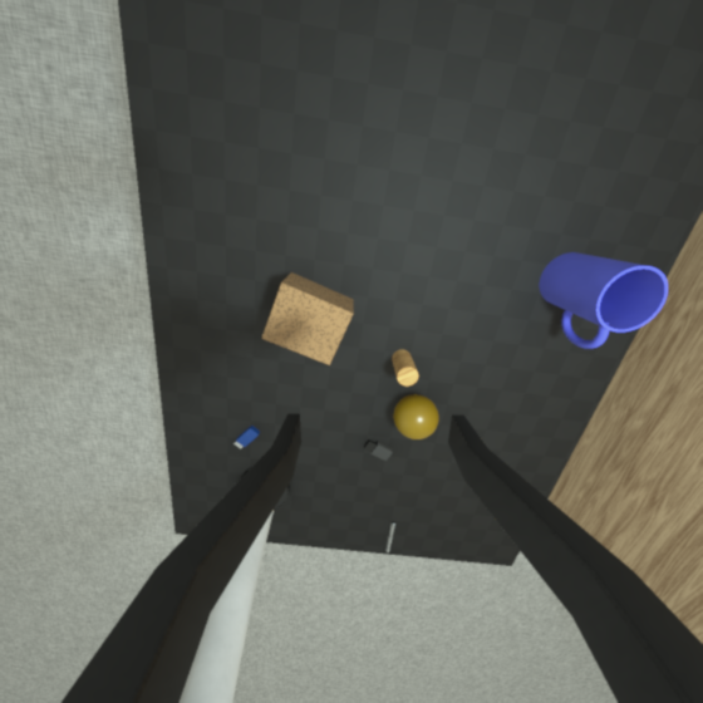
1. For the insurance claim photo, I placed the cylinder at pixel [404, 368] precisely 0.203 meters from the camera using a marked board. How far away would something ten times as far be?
2.03 meters
